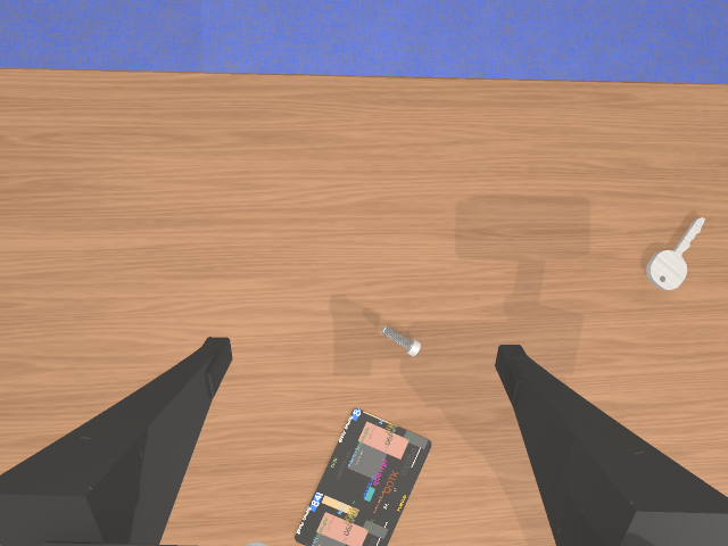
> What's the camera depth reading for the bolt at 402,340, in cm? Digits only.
24.3
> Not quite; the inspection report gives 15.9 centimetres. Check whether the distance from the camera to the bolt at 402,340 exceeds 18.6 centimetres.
Nope
